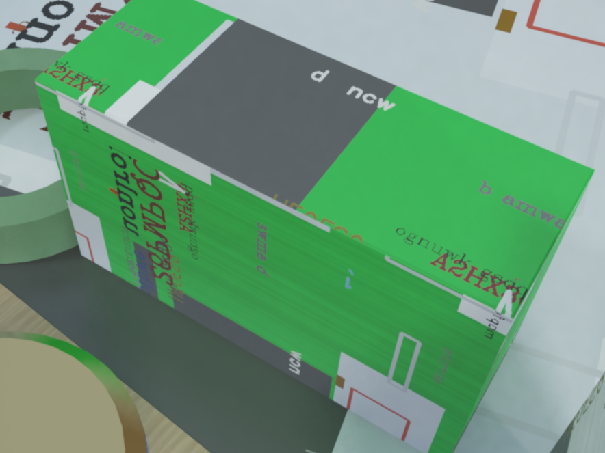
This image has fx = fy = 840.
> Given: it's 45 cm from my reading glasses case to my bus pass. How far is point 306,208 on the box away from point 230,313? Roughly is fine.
8 cm.
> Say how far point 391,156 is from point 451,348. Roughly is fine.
6 cm.
